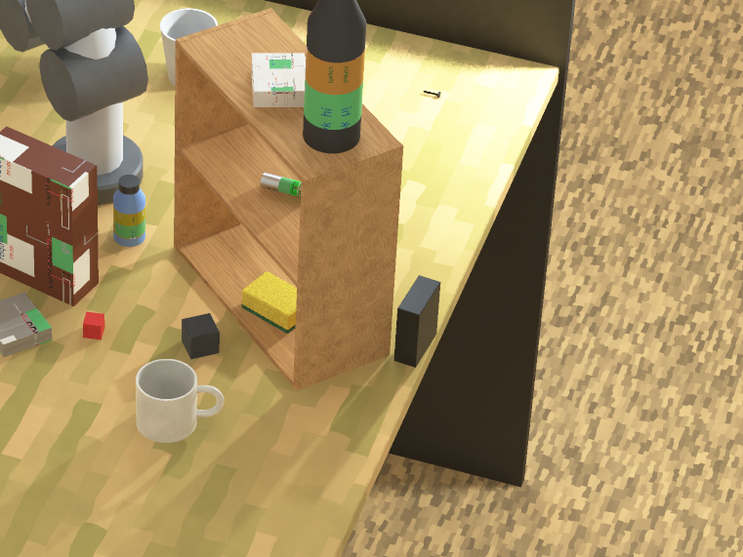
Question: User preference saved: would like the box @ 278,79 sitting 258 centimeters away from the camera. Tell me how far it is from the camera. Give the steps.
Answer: True size ≈ 6.9 cm
Edges: (252, 79), (304, 79)
Apparent size = 304 − 252 = 52 px
Focal length ≈ 3270 px
Distance from the camera = focal length × true size / apparent size = 3270 × 6.9 / 52 = 433.9 cm
